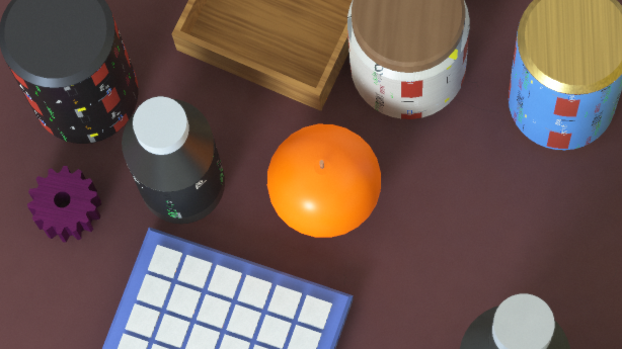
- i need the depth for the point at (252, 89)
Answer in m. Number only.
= 1.36
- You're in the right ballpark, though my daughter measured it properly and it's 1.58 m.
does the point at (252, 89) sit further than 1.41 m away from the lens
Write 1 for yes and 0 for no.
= 1
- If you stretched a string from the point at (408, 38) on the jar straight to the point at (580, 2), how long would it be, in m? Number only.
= 0.12
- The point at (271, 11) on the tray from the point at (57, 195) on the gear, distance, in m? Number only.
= 0.21
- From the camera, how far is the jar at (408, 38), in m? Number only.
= 1.46
